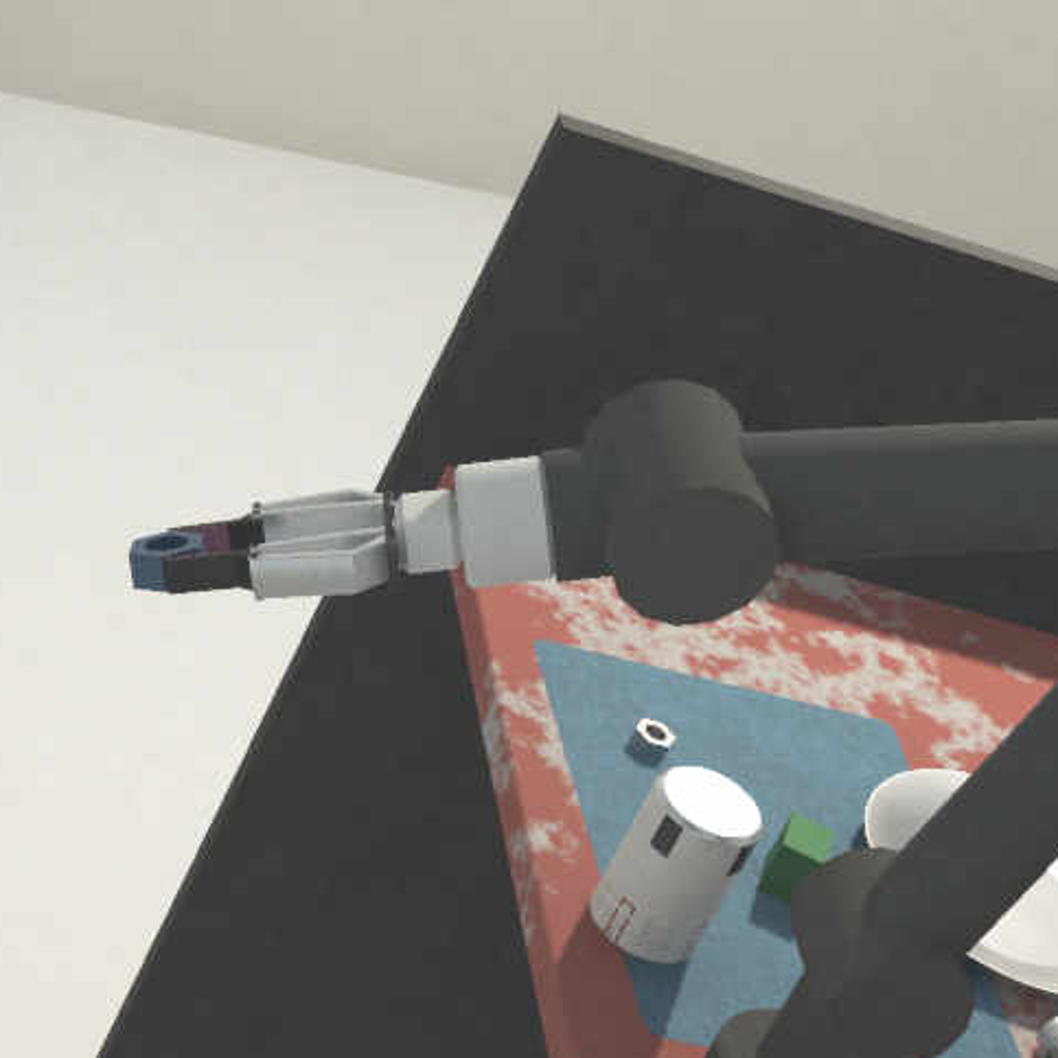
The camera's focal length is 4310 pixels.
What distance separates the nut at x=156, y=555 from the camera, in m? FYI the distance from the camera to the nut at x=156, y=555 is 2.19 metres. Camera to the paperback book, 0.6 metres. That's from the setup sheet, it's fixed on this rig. 2.19
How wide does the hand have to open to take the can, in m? 0.07
